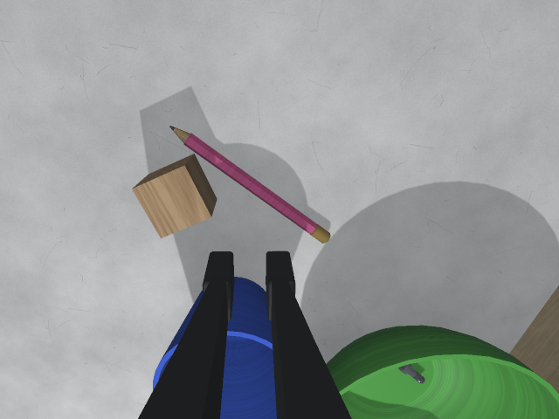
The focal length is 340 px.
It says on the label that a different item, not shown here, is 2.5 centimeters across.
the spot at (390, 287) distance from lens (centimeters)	26.9
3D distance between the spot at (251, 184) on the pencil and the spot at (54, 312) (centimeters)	18.7
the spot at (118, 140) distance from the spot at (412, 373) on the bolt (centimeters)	28.2
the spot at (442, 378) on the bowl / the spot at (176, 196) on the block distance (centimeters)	26.3
